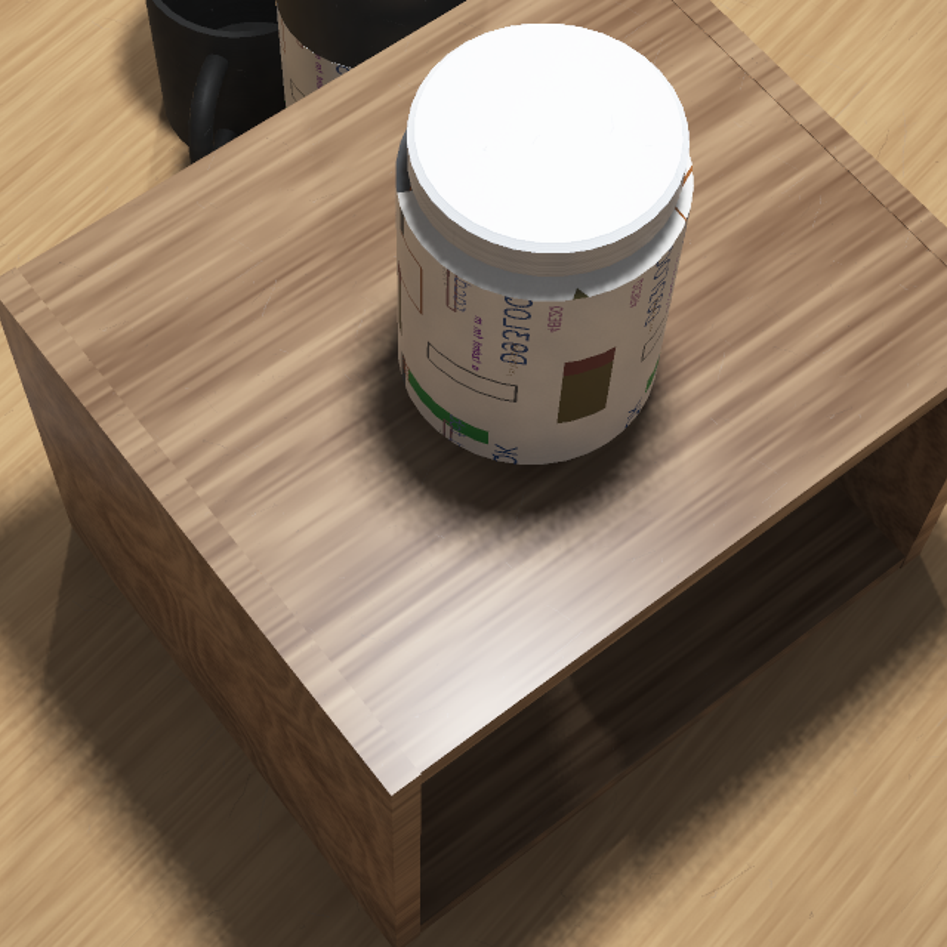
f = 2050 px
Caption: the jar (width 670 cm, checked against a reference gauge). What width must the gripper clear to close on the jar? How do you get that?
670 cm can't be right, so I'll go by the picture.
Depth ≈ 55.7 cm
Opposite edges: (397, 244), (682, 244)
Span in pixels = 682 - 397 = 285 px
Real span = depth · span in pixels / focal length = 55.7 · 285 / 2050 = 7.7 cm
